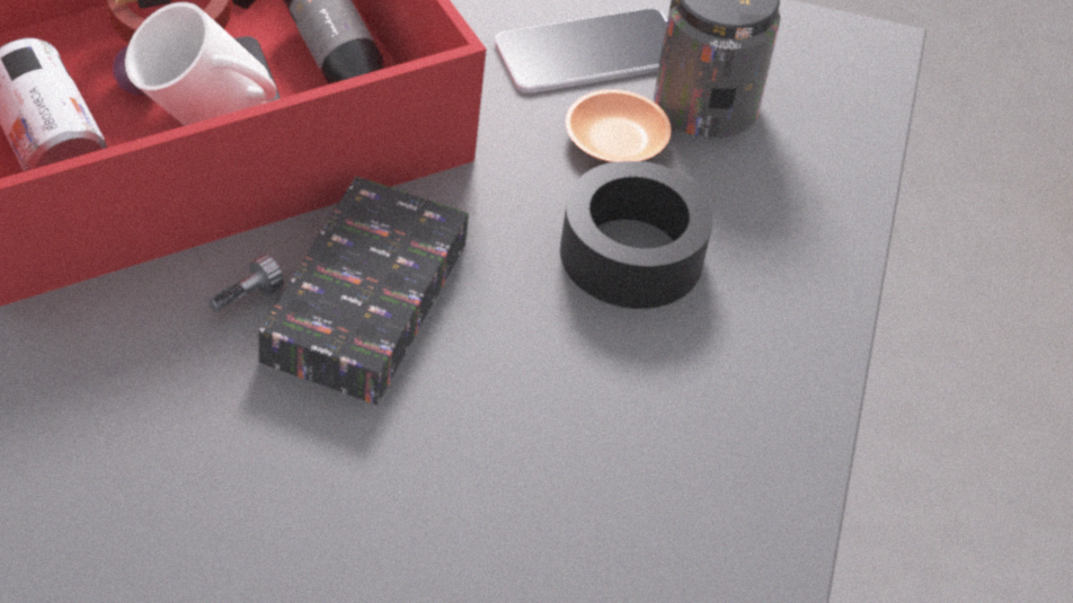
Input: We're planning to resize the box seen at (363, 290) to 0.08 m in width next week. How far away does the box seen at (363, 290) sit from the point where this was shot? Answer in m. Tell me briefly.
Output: It's 1.55 m away.
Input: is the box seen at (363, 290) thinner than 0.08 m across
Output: No
